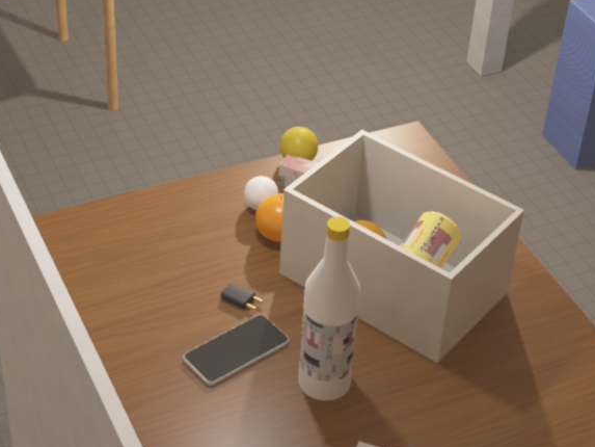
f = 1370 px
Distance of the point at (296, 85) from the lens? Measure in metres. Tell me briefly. Depth: 3.92 m.
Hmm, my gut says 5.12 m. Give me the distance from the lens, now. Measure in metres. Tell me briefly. 3.92 m, roughly.
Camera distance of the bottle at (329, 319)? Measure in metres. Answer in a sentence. I'd estimate 1.86 m.
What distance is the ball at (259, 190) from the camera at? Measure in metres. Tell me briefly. Roughly 2.24 m from the viewpoint.
